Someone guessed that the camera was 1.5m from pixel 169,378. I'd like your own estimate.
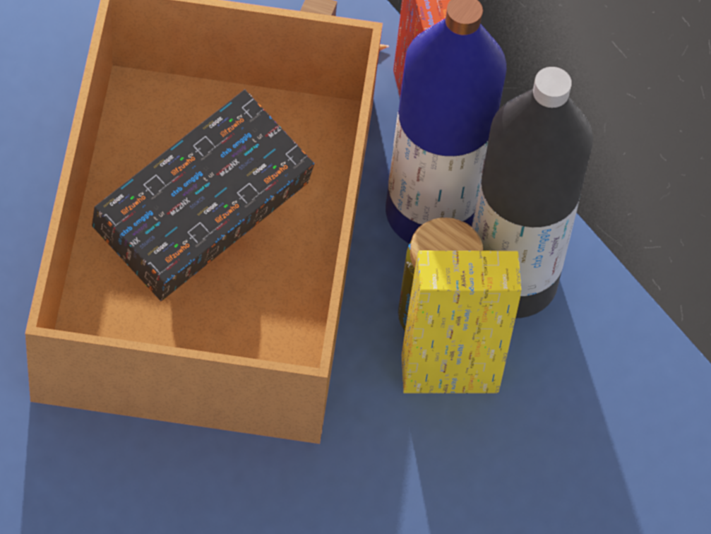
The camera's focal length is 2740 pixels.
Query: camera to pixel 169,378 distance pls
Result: 2.37m
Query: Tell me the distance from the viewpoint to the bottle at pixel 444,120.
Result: 2.37m
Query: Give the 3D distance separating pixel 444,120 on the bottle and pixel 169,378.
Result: 0.33m
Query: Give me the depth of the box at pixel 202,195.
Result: 2.41m
